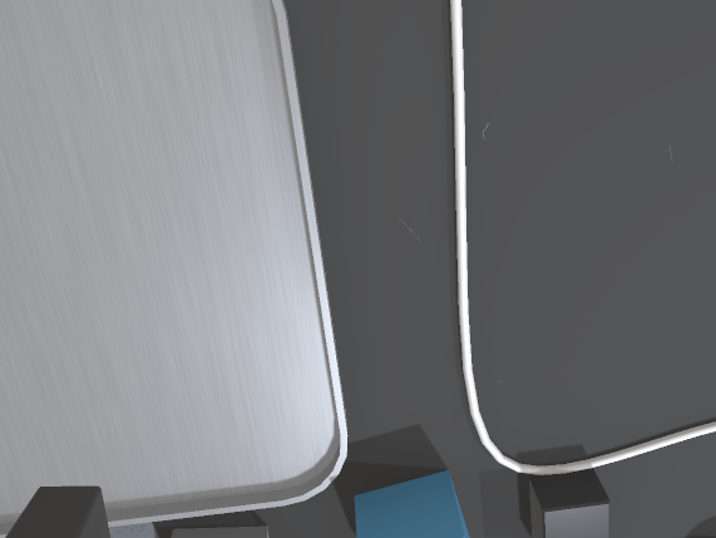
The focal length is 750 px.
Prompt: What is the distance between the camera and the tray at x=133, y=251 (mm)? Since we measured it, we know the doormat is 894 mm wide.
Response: 291 mm

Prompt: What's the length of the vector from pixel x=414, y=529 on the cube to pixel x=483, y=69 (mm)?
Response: 185 mm

